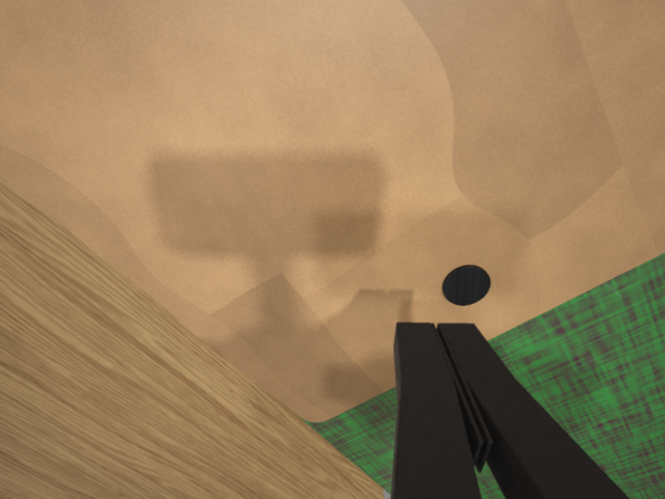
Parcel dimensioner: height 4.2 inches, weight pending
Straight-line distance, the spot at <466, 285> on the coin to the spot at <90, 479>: 76.9 inches.
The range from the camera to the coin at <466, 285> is 5.1 inches.
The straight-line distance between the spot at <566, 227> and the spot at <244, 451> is 59.5 inches.
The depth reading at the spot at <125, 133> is 4.1 inches.
